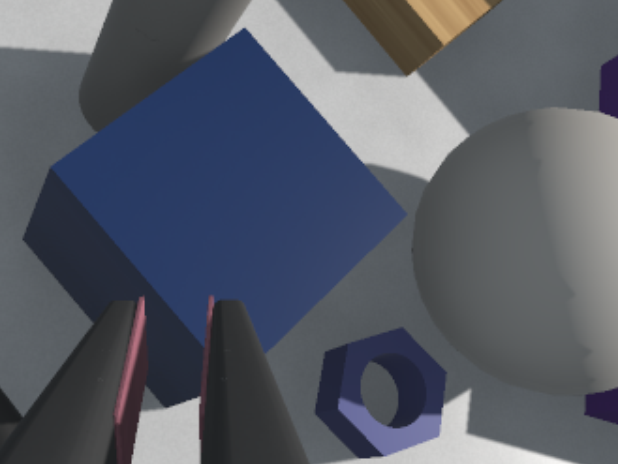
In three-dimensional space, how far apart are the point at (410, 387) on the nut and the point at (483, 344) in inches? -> ~1.1 in
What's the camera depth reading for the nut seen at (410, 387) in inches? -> Its depth is about 8.5 in.
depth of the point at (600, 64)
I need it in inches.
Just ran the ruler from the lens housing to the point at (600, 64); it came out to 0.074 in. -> It looks closer to 11 in, so I'd double-check that 0.074 in.
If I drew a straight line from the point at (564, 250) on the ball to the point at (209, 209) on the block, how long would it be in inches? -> Around 2.8 in.
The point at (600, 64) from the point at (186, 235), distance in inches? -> I get 6.8 in.
